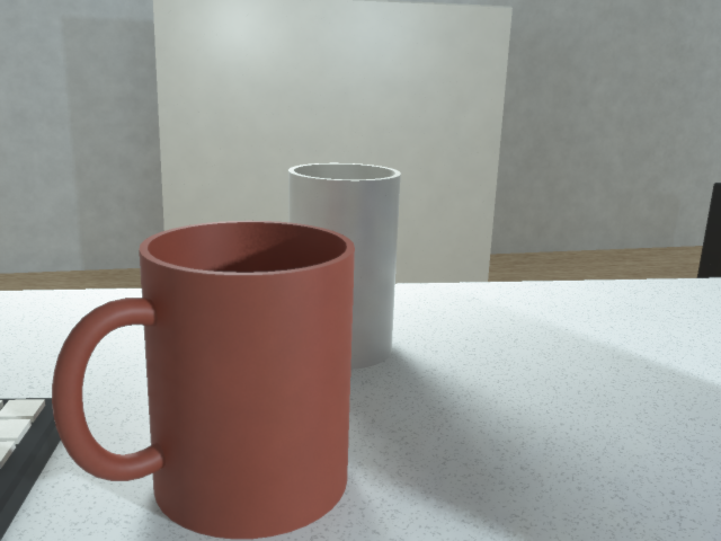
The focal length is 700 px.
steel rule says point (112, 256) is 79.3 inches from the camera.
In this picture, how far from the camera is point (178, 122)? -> The depth at point (178, 122) is 47 inches.
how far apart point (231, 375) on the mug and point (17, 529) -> From point (231, 375) on the mug to point (17, 529) it is 3.1 inches.
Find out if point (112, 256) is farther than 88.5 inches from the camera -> nope
